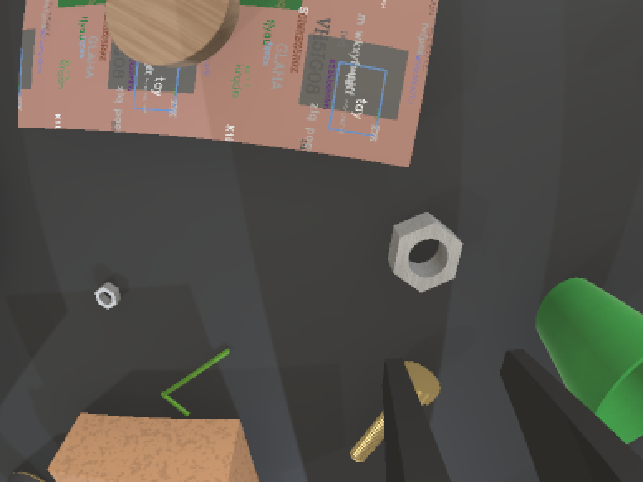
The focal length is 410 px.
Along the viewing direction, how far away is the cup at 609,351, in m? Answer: 0.153
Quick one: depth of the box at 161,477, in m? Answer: 0.203
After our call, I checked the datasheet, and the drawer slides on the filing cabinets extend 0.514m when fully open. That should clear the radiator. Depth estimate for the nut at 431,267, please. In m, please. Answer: 0.204
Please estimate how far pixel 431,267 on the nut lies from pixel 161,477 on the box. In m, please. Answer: 0.198
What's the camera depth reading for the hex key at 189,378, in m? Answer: 0.236
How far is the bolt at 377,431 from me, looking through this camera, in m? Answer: 0.234
